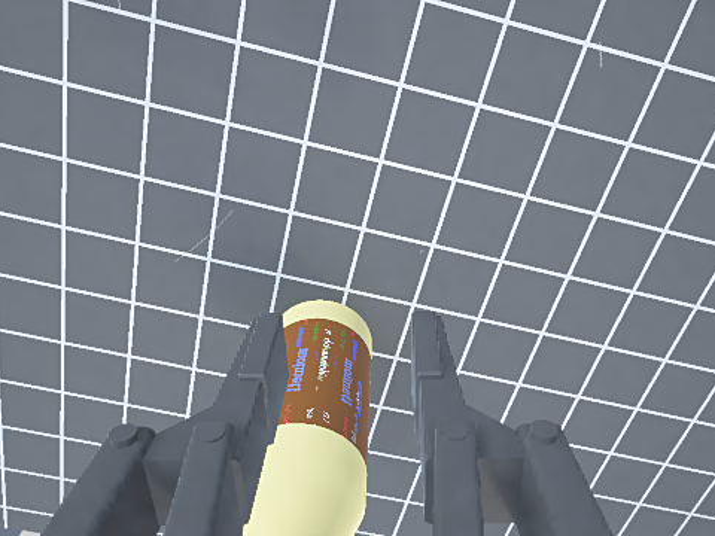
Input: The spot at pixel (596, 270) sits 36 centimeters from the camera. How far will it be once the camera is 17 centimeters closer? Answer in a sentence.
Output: Going by the figure you gave, it's 19 centimeters.
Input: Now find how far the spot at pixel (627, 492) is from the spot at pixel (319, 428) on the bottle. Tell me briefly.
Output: 28.4 centimeters
